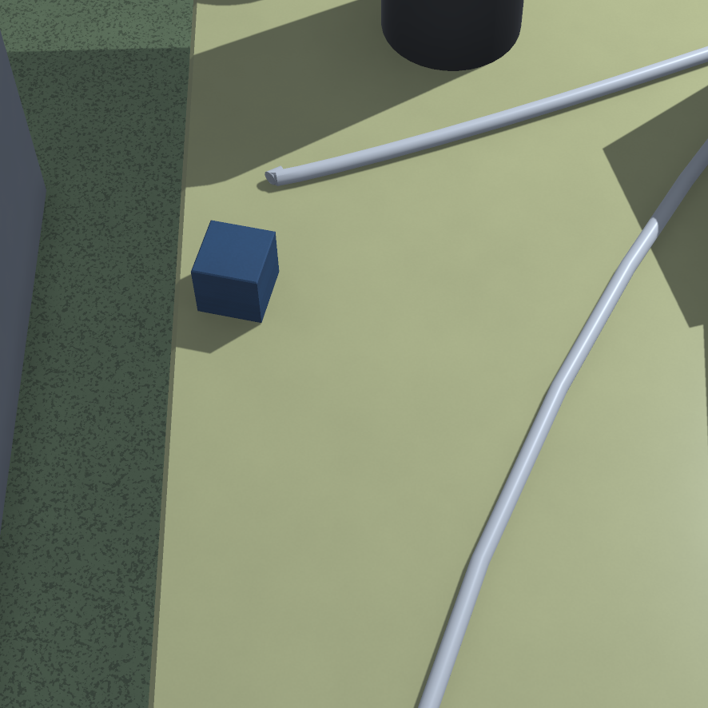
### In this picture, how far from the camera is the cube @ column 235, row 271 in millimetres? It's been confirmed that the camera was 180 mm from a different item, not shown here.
513

